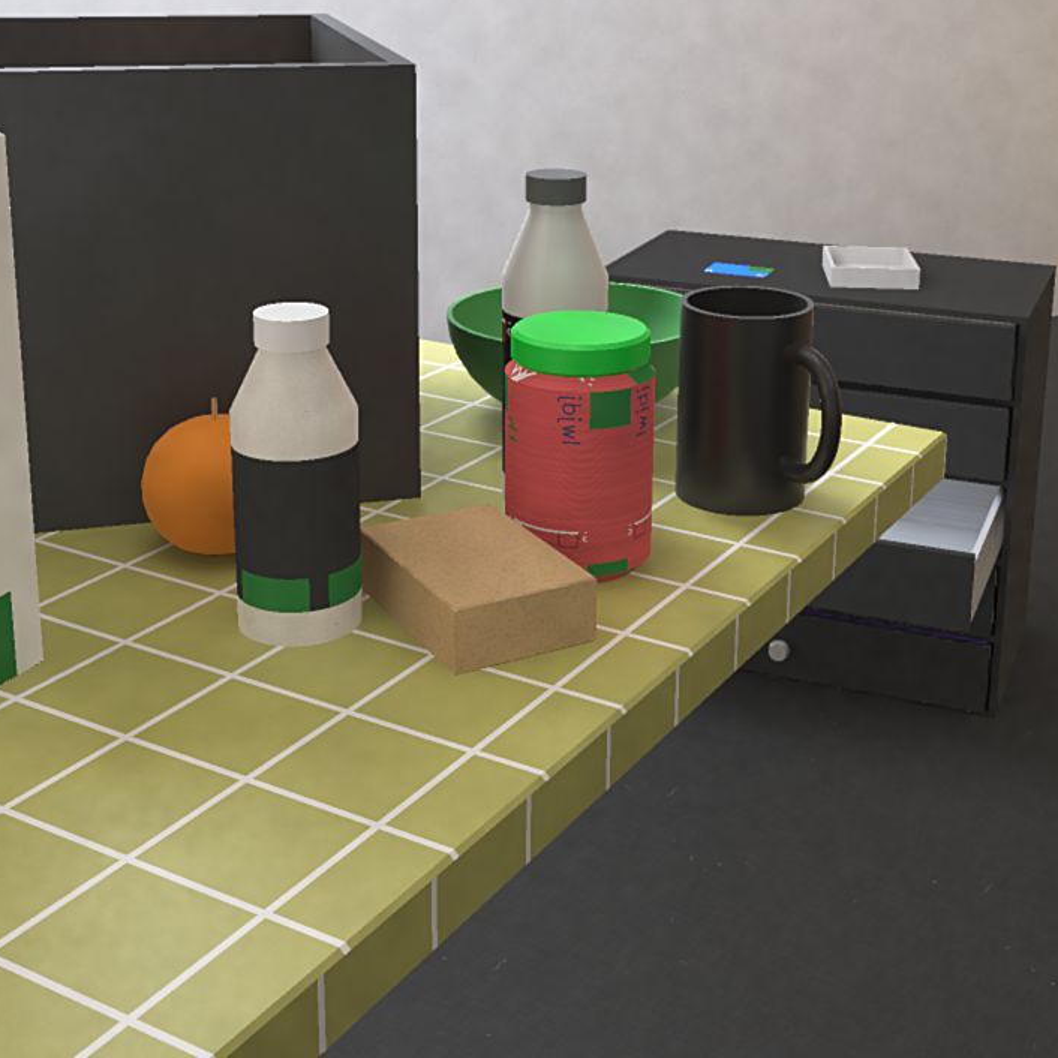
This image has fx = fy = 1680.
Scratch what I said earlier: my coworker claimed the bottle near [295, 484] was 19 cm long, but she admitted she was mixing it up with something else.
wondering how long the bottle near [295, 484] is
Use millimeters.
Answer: 140 mm.
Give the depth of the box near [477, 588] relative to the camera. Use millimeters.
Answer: 678 mm.
